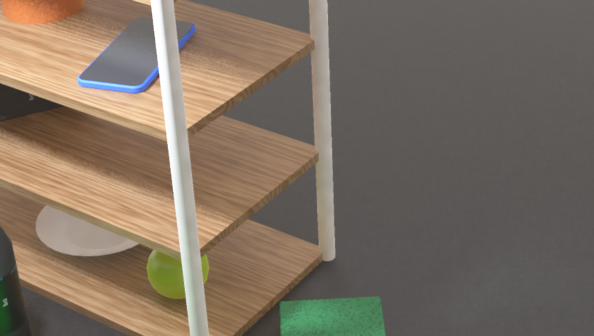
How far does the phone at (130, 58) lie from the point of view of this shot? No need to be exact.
~1.3 meters

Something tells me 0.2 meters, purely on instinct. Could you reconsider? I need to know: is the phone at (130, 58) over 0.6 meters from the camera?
yes

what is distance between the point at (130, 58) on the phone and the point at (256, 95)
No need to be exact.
~0.6 meters

